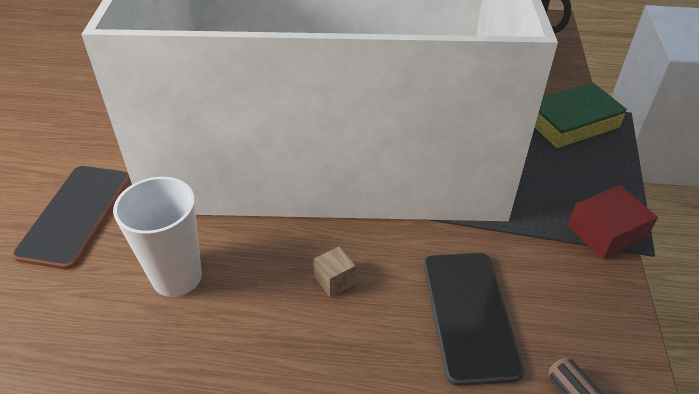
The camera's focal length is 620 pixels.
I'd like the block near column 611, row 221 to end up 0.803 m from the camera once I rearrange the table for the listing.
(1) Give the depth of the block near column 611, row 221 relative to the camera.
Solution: It's 0.629 m away.
